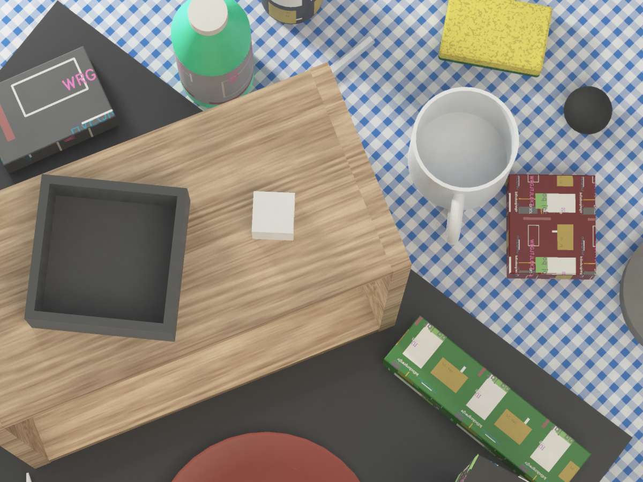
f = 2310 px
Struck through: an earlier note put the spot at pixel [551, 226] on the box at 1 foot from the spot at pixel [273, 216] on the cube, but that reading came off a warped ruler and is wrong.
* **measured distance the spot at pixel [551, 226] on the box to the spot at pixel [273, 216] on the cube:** 1.3 feet
